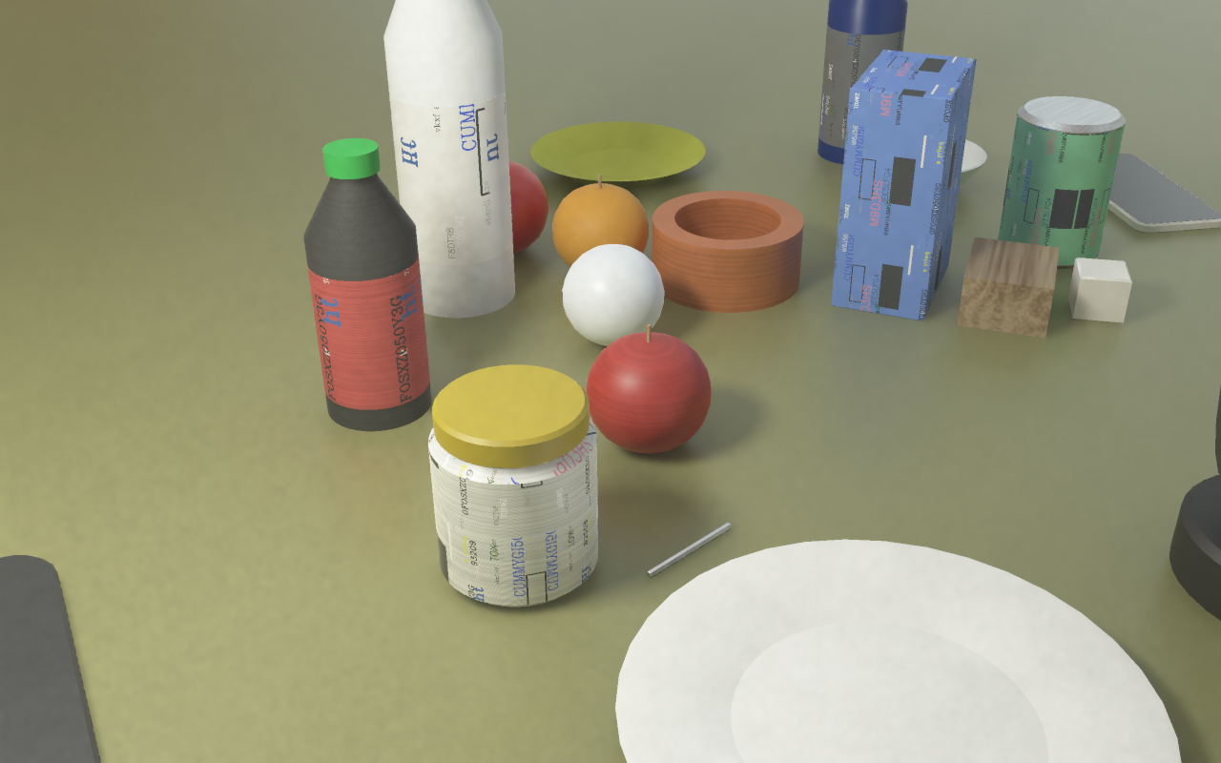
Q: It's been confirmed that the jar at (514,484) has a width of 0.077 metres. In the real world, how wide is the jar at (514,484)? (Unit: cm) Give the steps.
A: Real span = 7.7 cm (given)
Answer: 7.7 cm
